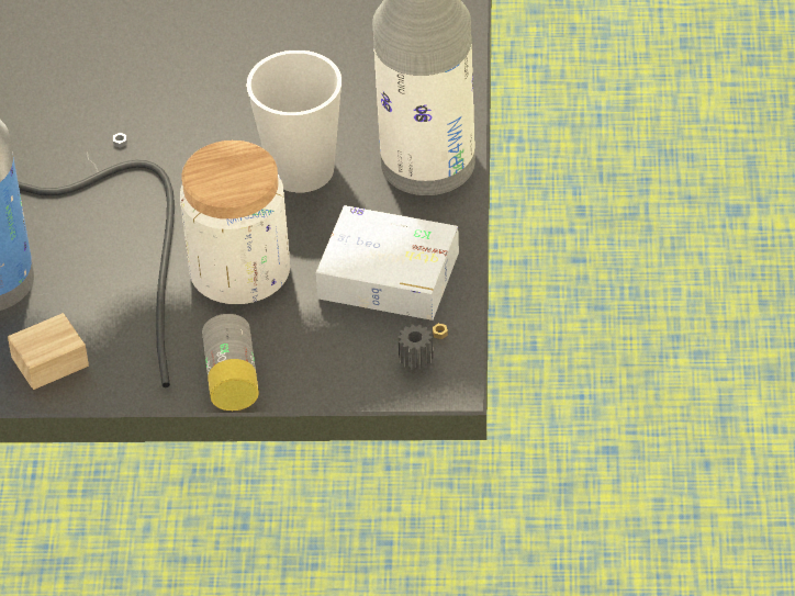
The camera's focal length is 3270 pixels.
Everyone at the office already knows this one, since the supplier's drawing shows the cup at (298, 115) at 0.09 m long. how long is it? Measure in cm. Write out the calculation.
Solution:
Real span = 9.0 cm, as given
So the length is 9.0 cm.
